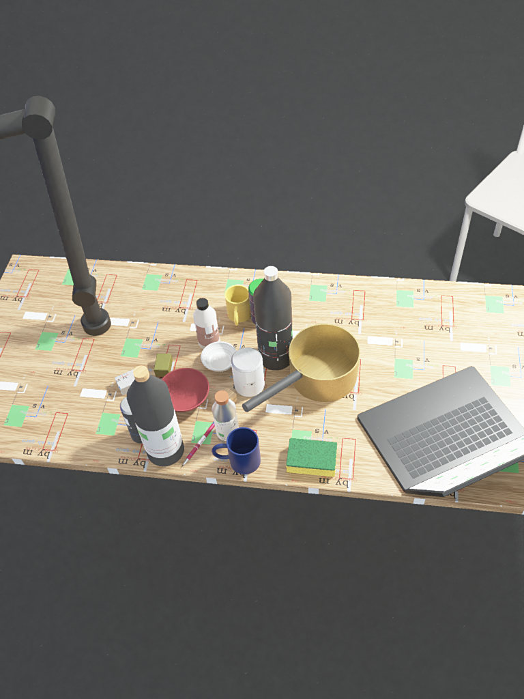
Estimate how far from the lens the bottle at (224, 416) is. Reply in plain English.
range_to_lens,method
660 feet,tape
It looks closer to 5.1 feet, so I'd double-check that 660 feet.
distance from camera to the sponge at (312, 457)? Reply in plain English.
I'd estimate 5.2 feet.
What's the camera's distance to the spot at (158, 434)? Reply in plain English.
Estimated at 5 feet.
